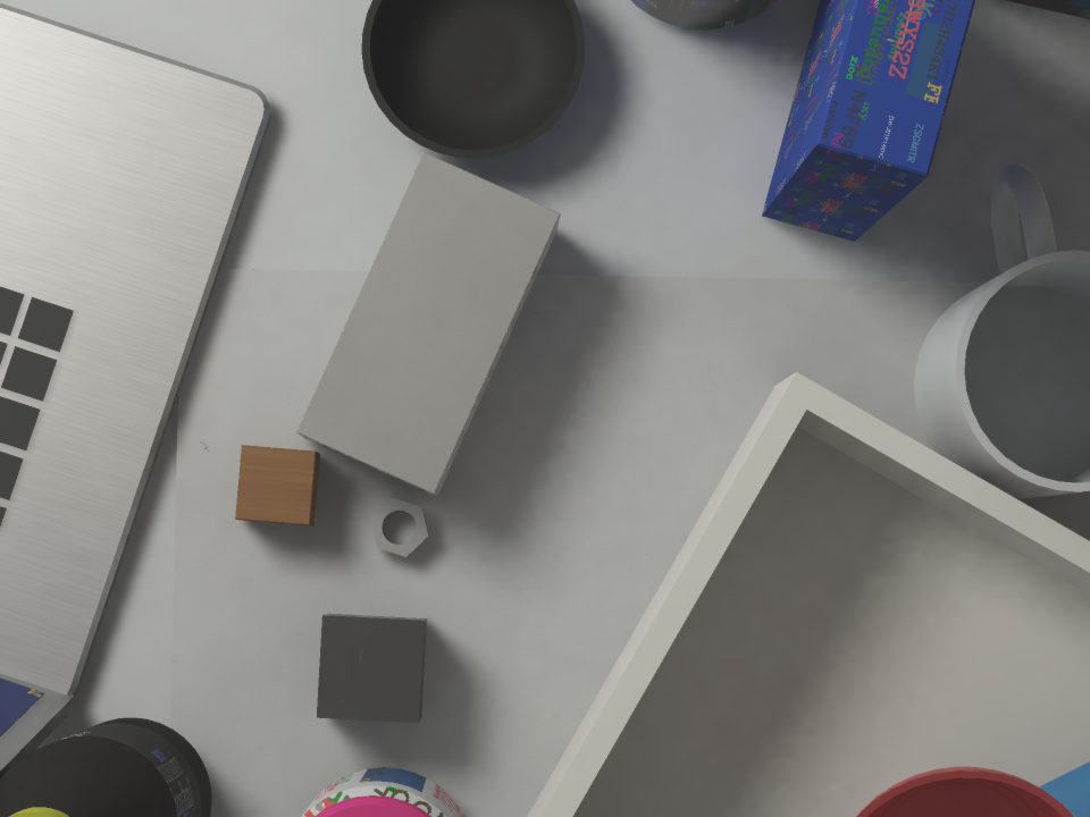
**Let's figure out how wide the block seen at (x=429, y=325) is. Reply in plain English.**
I'd put it at 5.4 centimeters.

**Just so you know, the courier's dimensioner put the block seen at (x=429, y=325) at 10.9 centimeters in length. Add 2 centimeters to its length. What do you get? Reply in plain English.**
That would be 12.9 centimeters.

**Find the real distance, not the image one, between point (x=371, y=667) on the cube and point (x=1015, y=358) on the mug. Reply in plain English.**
It comes to 26.4 centimeters.

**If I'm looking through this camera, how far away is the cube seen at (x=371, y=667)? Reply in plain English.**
103.8 centimeters from the camera.

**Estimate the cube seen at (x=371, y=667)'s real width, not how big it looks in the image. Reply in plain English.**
3.7 centimeters wide.

